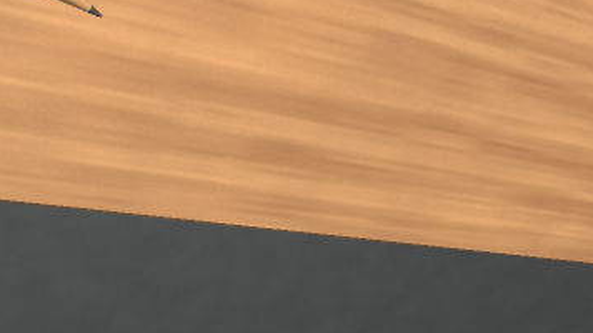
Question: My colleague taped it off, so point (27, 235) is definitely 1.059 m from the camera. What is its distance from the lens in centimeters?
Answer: 105.9 cm.

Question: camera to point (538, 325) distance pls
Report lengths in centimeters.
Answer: 164.7 cm.

